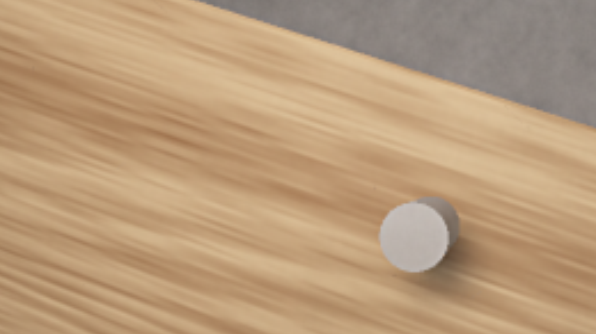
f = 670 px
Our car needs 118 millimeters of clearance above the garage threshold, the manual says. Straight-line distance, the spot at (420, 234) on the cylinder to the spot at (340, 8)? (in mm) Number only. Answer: 904
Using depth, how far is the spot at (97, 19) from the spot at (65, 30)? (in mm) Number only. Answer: 18
